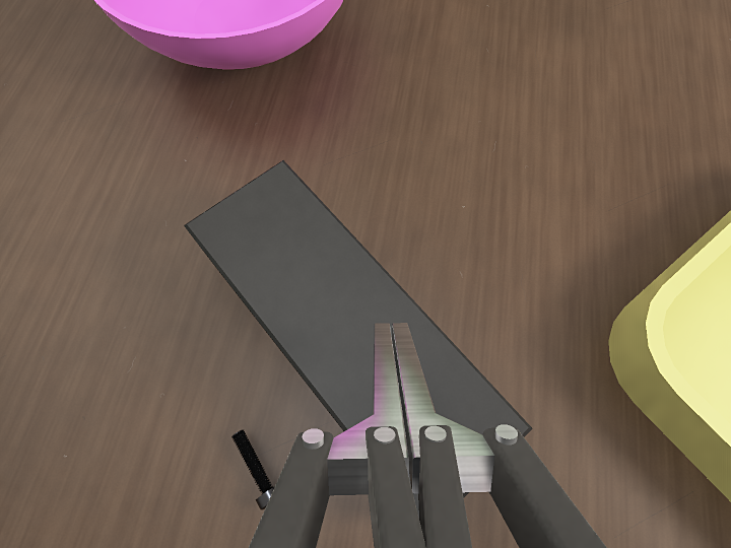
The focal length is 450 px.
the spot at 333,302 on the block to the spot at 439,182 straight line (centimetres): 11
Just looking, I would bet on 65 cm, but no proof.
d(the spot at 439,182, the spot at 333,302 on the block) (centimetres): 11
